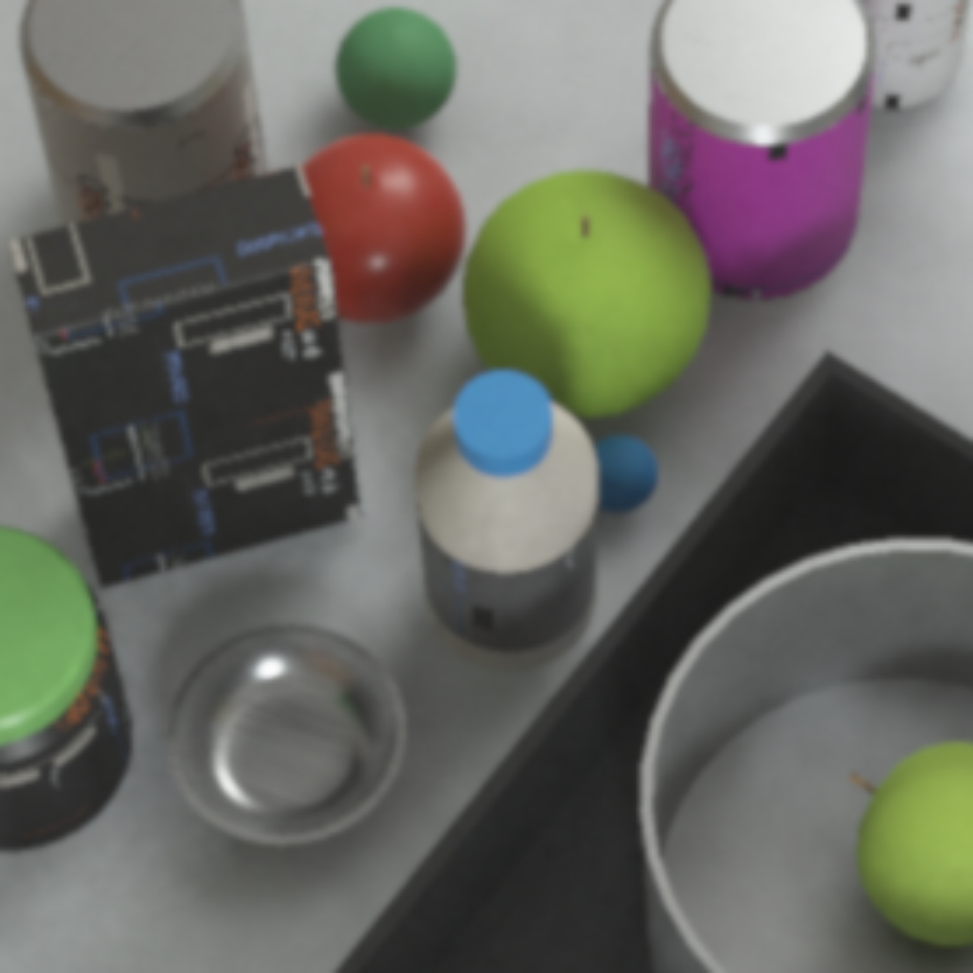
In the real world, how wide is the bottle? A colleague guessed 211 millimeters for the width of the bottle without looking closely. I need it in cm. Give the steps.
Distance ≈ 120.4 cm
Endpoints: (418, 521), (596, 521)
Span in the image = 596 - 418 = 178 px
Focal length ≈ 3880 px
Actual span = distance × span in the image / focal length = 120.4 × 178 / 3880 = 5.5 cm
